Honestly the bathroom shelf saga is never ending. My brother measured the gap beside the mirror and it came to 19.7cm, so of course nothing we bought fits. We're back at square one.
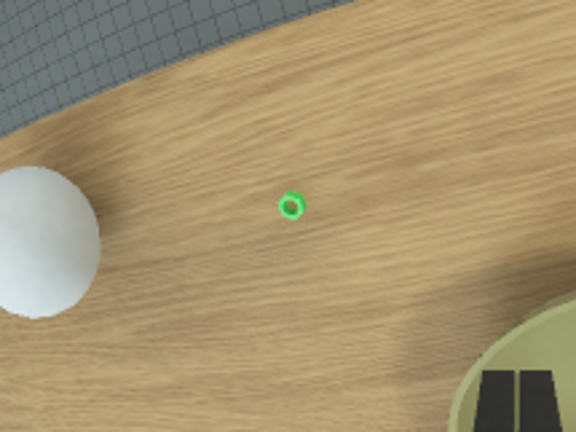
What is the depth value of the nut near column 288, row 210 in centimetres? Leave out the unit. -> 23.5
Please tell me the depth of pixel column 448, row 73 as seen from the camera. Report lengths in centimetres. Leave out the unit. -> 19.2
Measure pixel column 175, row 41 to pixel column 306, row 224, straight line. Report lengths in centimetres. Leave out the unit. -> 94.5
